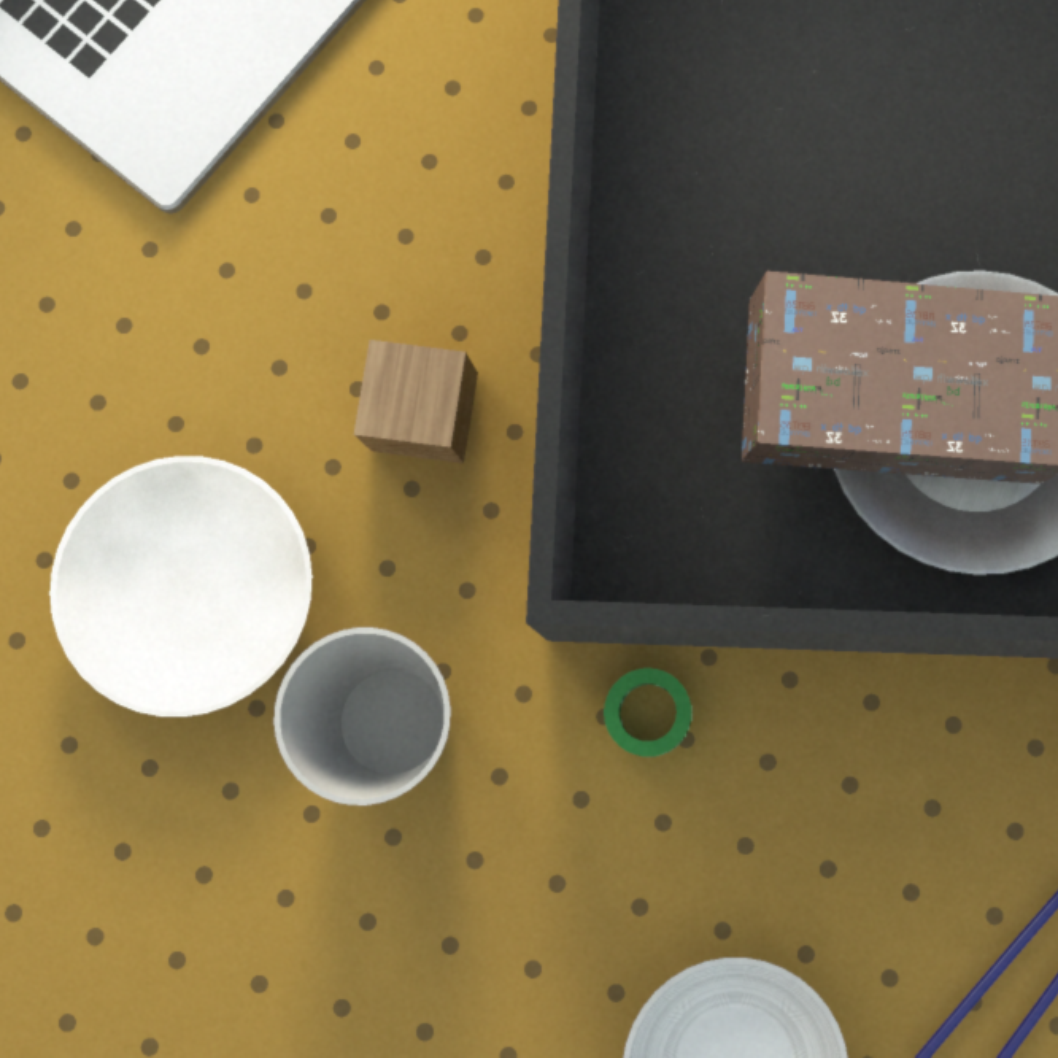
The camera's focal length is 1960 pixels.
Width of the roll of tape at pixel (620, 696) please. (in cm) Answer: Approx. 4.8cm
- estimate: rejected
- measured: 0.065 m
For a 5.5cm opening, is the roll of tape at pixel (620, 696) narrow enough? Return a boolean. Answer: False
